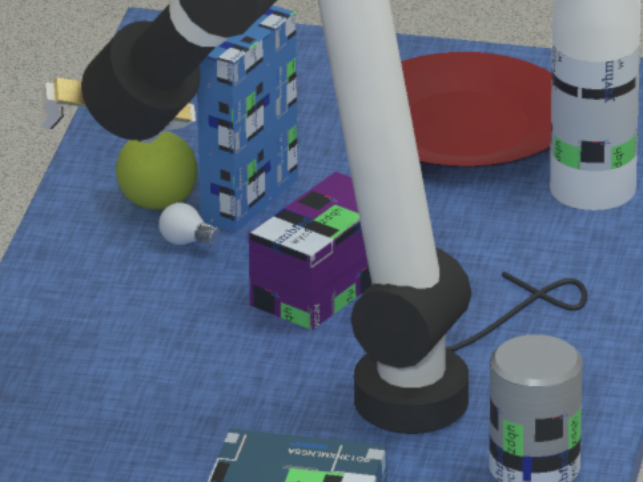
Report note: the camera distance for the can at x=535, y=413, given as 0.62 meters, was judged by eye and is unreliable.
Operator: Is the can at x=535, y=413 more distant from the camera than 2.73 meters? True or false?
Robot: True
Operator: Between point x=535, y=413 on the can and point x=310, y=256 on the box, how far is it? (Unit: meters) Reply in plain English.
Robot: It's about 0.31 meters.
